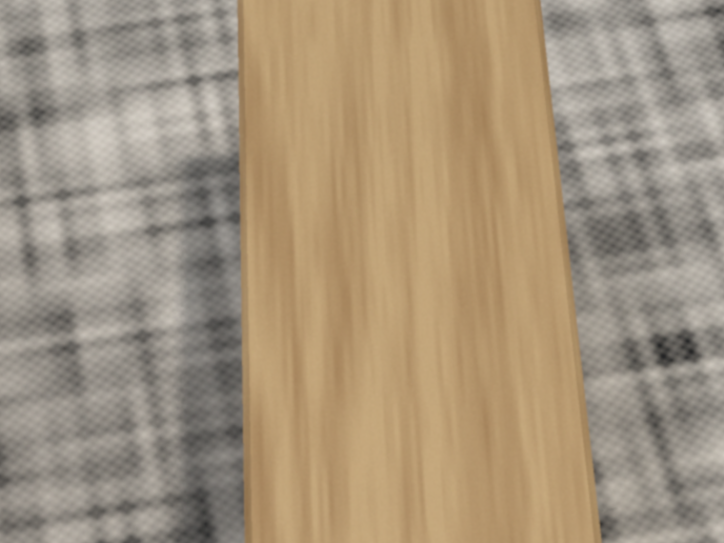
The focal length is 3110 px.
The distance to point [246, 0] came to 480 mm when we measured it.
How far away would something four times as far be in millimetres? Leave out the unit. 1920
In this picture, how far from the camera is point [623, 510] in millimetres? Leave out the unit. 490
